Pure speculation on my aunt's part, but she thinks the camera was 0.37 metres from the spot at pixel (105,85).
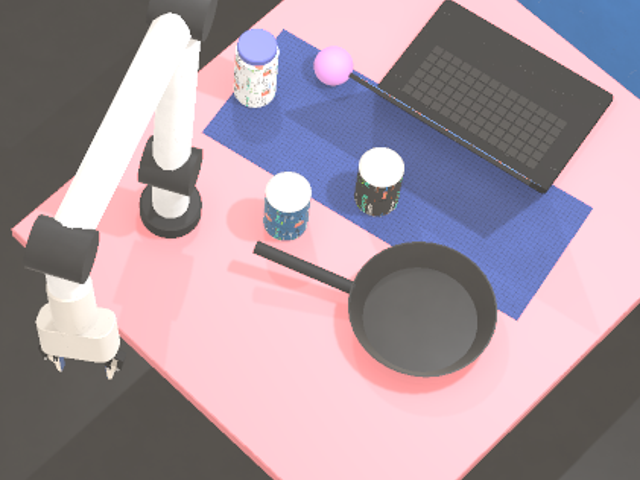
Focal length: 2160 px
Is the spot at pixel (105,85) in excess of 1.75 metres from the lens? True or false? true
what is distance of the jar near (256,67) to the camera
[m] 3.54
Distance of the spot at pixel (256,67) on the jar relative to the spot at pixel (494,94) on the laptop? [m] 0.43
